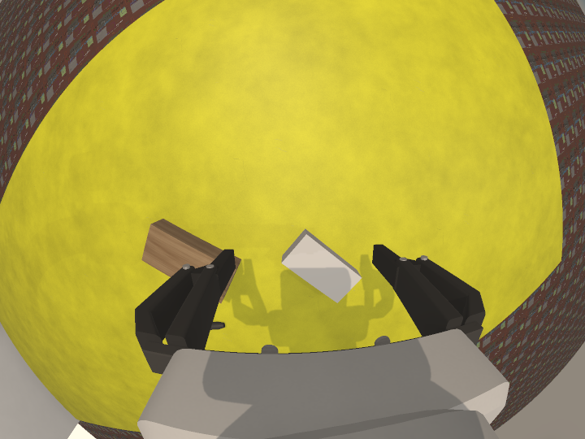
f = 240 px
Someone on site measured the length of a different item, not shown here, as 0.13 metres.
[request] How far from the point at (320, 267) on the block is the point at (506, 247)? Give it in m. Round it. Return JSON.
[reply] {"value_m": 0.26}
